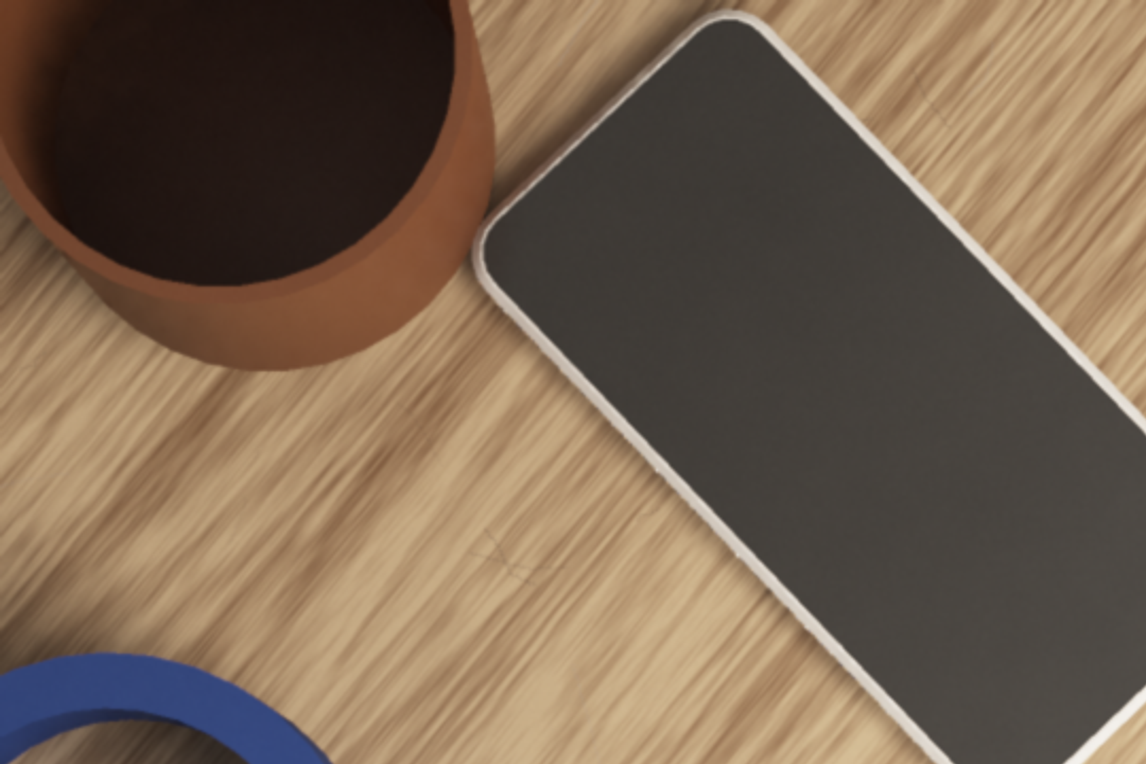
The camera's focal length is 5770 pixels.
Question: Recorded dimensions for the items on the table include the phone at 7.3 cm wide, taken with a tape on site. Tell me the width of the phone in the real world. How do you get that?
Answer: Actual span = 7.3 cm (as stated)
No estimate is needed, so the answer is 7.3 cm.
